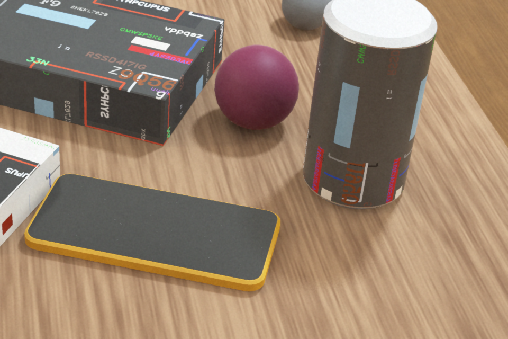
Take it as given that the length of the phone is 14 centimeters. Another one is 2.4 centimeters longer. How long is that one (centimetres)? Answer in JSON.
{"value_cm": 16.4}

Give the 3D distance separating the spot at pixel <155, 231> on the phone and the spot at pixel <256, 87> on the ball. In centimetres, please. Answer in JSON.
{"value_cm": 12.7}

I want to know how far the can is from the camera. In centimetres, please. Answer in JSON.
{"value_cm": 61.3}

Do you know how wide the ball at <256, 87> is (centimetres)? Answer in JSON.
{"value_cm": 5.5}

